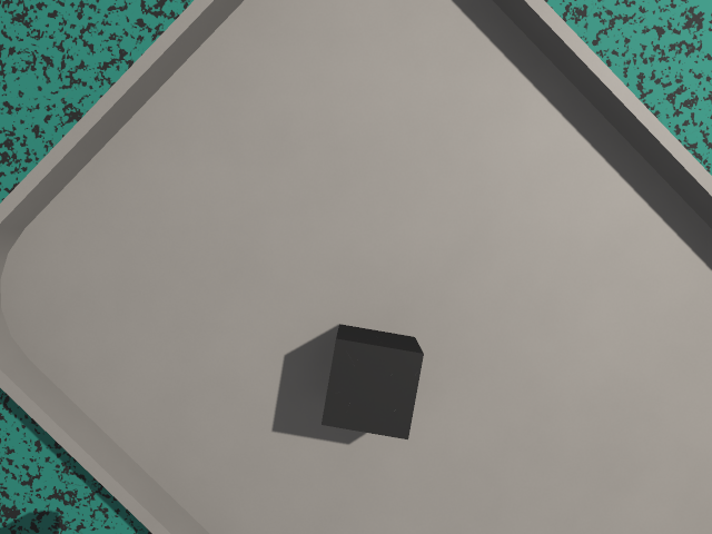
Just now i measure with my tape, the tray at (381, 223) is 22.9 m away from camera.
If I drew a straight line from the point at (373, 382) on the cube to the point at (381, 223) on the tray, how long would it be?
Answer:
Close to 6.8 centimetres.
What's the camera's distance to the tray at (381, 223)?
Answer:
About 22.9 centimetres, going by the photo. Is 22.9 m a typo?
